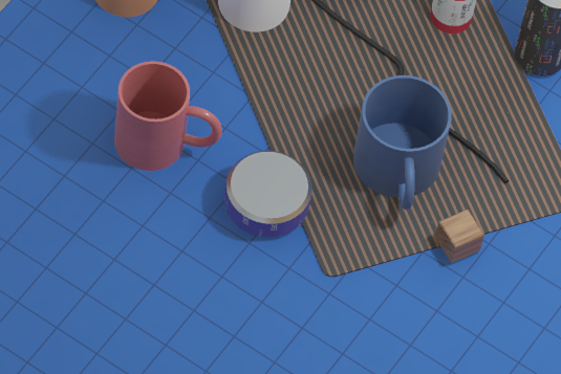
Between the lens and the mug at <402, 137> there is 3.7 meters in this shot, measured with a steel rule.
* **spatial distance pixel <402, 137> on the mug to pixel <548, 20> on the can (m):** 0.19
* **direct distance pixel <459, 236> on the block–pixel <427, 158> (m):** 0.08
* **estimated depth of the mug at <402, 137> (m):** 3.7
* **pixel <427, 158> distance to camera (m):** 3.61
